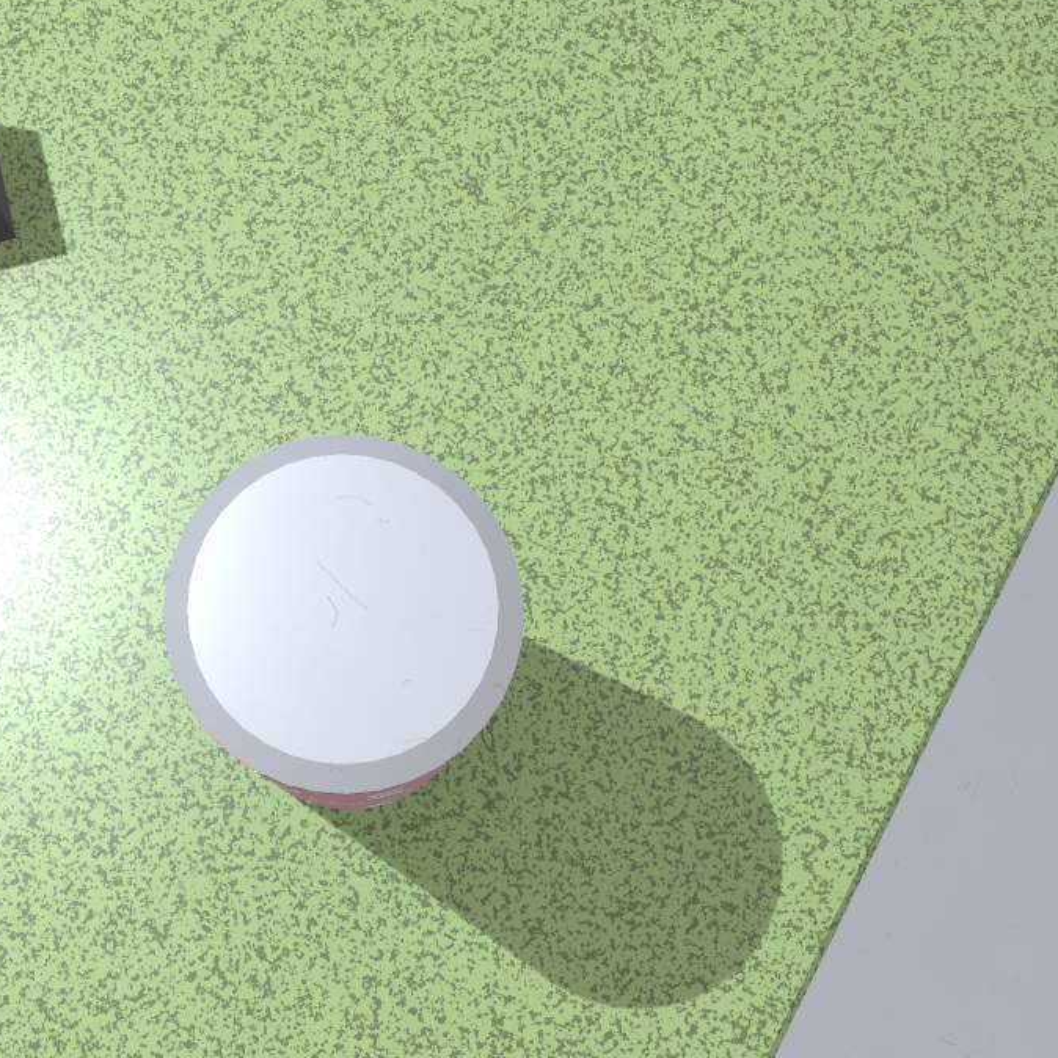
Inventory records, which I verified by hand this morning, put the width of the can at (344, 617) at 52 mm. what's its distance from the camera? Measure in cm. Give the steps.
Actual span: about 5.2 cm (given)
Edge pixels: (216, 740), (470, 486)
Span in the image = sqrt((470 - 216)^2 + (740 - 486)^2) = 359 px
Focal length: about 1720 px
Distance from the camera = focal length * actual span / span in the image = 1720 * 5.2 / 359 = 24.9 cm
